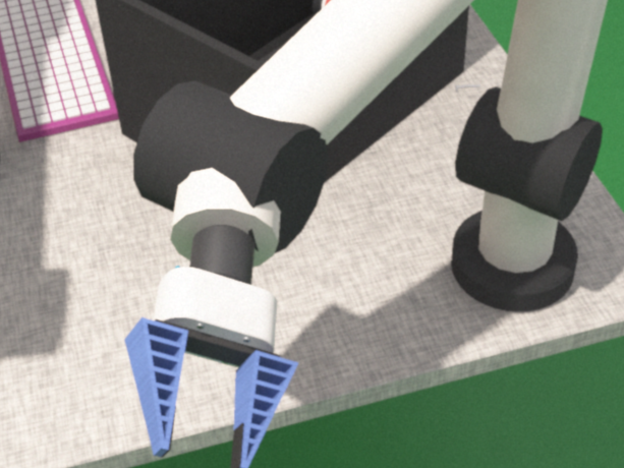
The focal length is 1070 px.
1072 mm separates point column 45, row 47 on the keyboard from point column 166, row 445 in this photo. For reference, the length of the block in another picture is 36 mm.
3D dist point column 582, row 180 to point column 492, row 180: 108 mm
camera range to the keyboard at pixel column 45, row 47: 1685 mm
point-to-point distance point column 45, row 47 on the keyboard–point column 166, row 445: 1072 mm
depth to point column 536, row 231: 1241 mm
